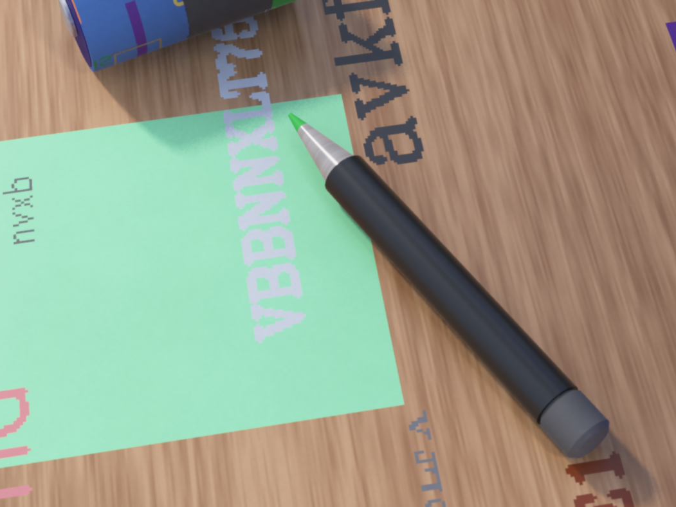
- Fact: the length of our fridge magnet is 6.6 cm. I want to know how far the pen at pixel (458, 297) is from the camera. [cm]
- 27.2 cm
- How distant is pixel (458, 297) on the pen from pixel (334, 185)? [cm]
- 3.7 cm
